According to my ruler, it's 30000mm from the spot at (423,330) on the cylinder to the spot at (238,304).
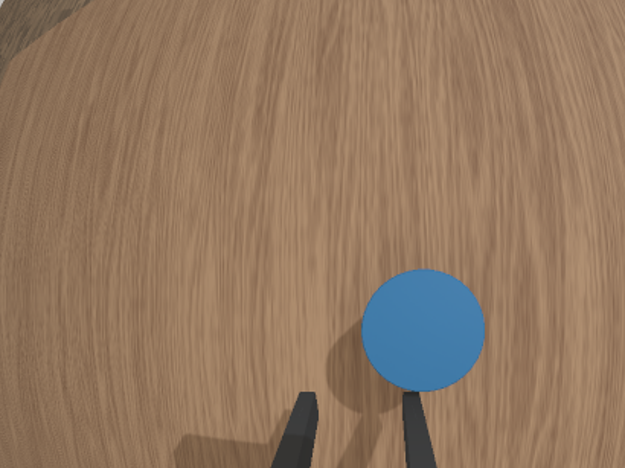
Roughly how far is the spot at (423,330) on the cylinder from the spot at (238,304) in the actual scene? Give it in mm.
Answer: Roughly 113mm. The 30000mm figure must have the wrong number or unit.
